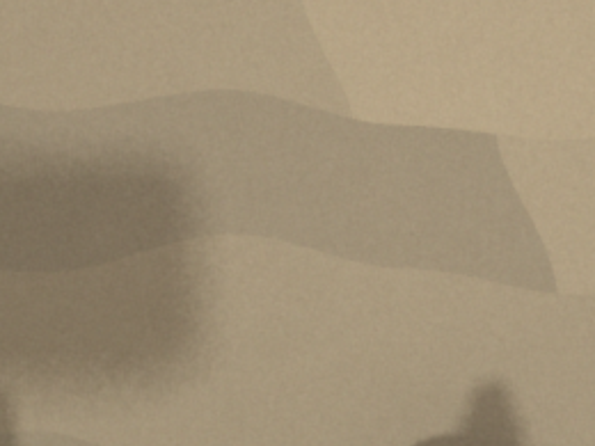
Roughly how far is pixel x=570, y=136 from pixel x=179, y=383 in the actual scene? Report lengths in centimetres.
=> 8.9 cm.
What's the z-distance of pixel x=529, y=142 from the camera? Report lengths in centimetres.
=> 18.8 cm.
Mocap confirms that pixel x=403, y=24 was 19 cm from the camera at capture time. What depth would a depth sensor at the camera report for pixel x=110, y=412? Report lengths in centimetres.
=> 16 cm.
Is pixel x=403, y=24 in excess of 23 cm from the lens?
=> No.
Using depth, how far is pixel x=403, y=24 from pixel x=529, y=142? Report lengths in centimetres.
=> 3.4 cm.
